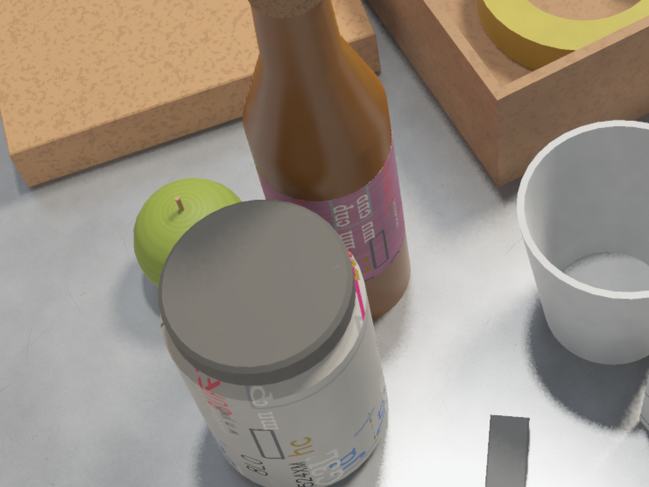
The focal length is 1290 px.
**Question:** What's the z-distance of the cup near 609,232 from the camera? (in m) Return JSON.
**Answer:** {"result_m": 0.617}

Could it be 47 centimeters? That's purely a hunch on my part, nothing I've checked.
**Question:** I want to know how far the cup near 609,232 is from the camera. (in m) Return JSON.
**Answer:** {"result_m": 0.617}

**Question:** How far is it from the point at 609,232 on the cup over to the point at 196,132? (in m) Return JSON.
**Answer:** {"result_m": 0.229}

